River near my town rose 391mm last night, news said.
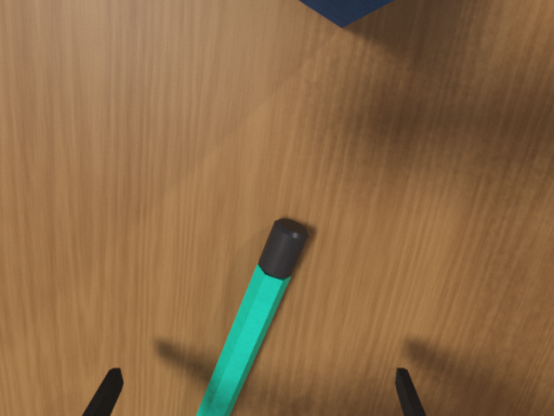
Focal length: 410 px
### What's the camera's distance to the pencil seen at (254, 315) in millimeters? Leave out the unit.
116

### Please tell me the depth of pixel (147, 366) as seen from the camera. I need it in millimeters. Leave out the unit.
135

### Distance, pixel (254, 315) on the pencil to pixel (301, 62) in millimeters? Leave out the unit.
70

